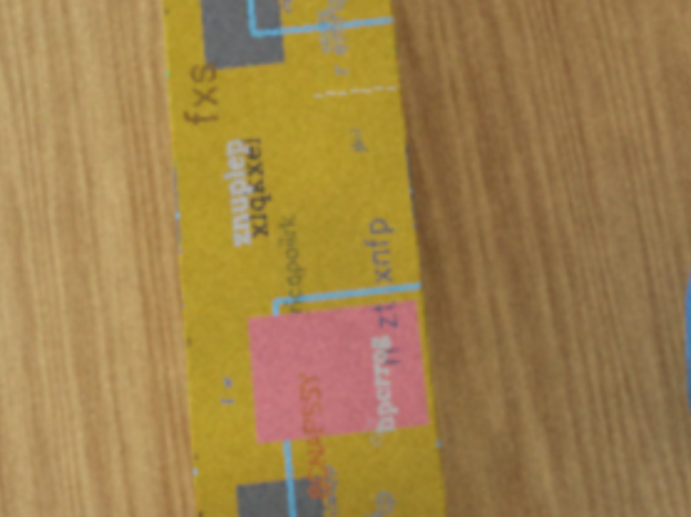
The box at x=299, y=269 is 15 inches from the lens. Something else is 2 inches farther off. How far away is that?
17 inches
